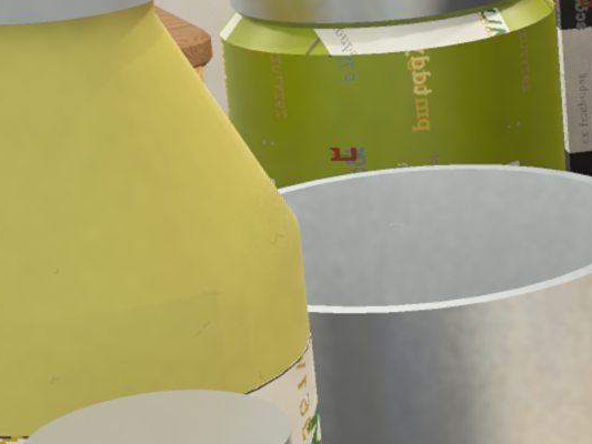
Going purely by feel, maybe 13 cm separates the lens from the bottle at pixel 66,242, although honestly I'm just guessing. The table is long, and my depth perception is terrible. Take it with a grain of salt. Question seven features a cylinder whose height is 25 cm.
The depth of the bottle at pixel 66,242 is 27.5 cm.
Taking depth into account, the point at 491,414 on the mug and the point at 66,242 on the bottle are 11 cm apart.
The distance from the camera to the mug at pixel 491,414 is 36.3 cm.
